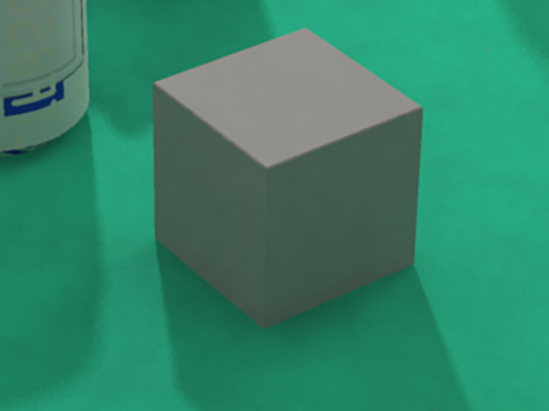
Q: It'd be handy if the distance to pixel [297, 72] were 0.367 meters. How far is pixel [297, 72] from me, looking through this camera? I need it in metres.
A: Estimated at 0.716 meters.
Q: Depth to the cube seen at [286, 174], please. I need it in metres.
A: Depth: 0.679 meters.
